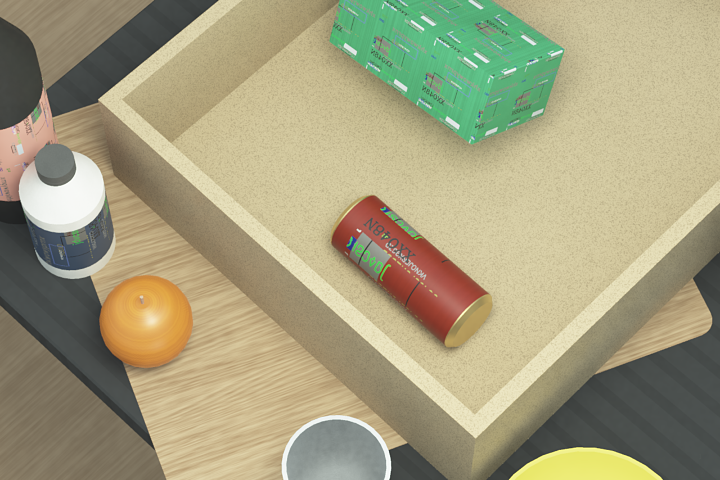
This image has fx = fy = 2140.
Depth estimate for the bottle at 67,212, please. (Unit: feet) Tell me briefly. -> The depth is 5.3 ft.
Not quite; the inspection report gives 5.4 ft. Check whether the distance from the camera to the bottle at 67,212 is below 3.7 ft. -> no
